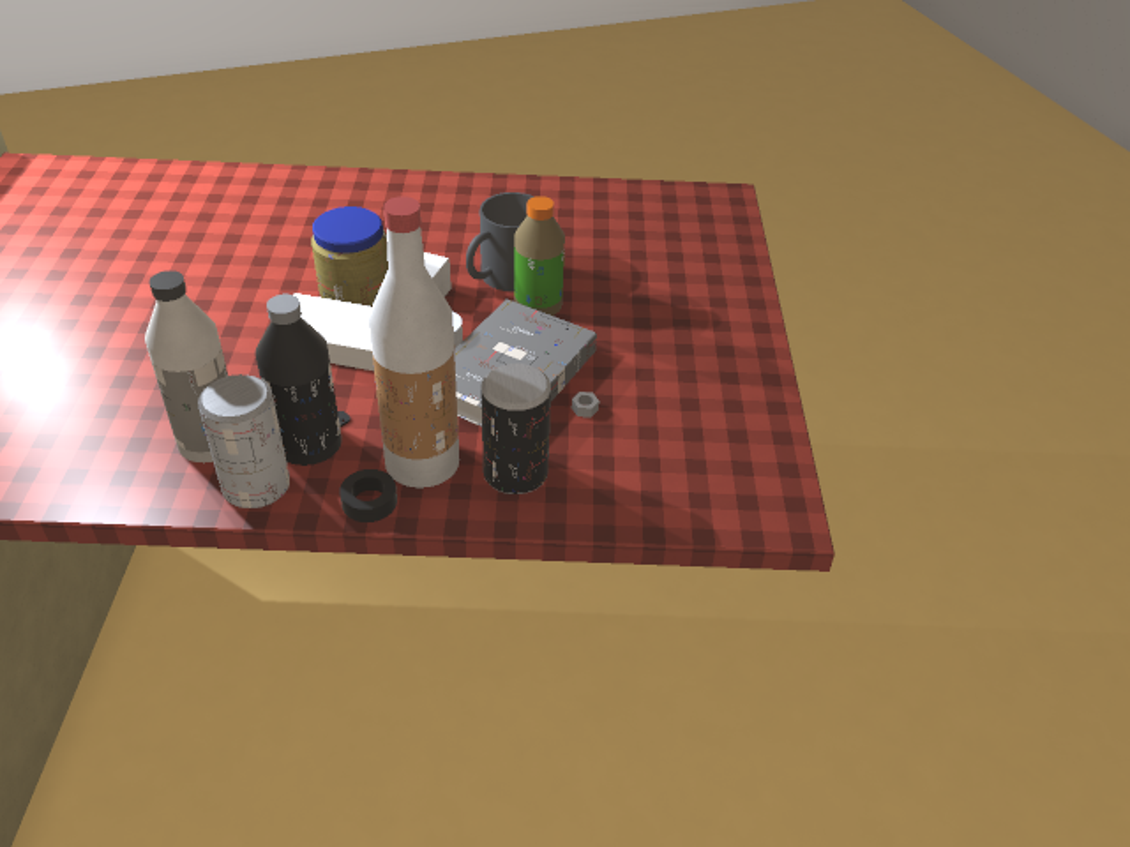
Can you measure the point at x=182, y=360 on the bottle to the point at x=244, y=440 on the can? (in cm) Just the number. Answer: 9.9
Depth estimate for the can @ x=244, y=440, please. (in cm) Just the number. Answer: 95.5
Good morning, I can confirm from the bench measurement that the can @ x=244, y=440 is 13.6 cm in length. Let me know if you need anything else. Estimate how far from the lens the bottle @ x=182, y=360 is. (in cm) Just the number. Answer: 100.4
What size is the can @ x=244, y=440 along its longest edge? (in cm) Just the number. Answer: 13.6
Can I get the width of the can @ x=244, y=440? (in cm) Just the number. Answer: 6.5
